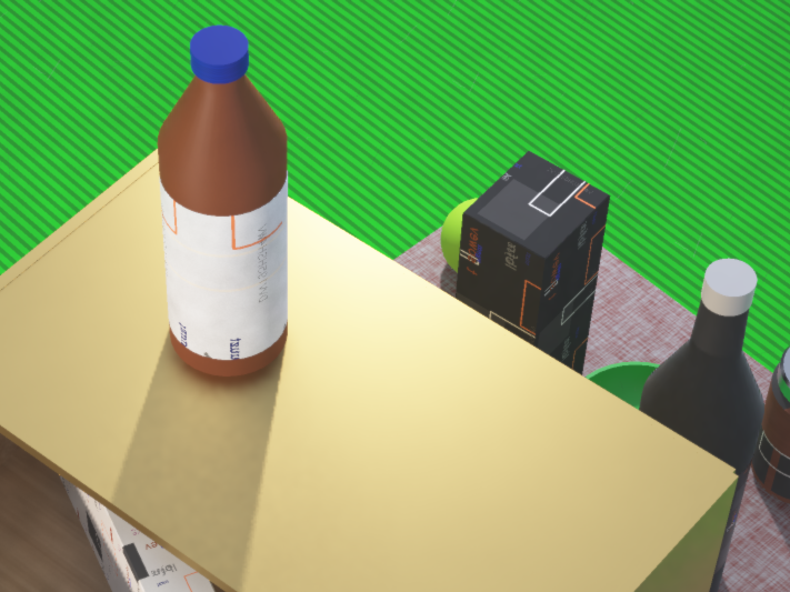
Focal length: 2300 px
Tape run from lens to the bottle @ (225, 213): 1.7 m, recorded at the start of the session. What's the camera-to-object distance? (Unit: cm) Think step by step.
Distance from the camera = 170.0 cm (your figure)
Answer: 170.0 cm
